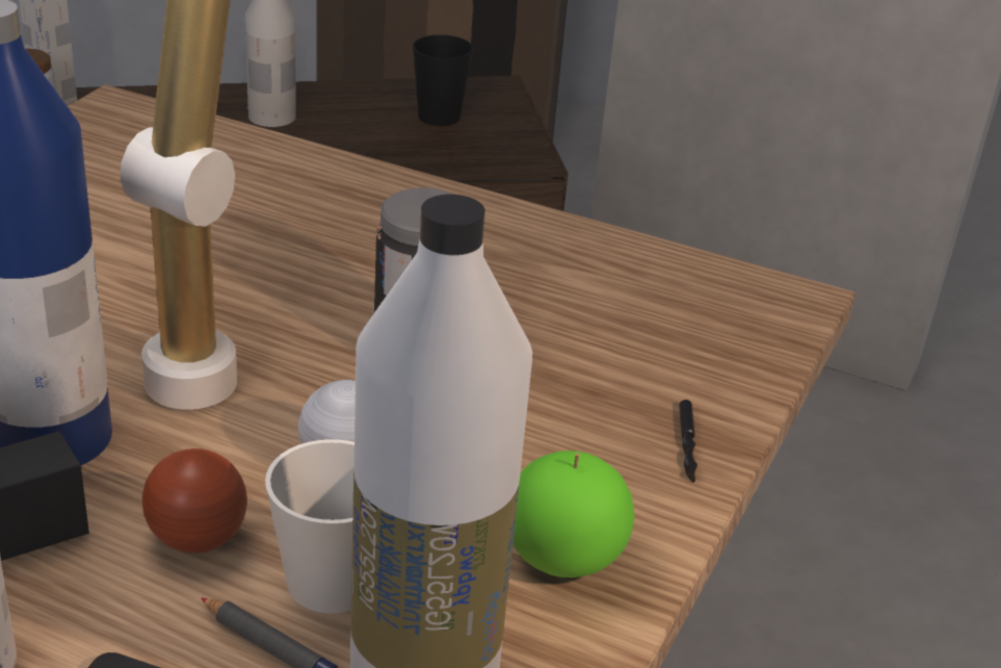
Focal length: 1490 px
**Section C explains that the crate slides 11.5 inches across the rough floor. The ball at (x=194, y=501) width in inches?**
It measures about 2.5 inches.

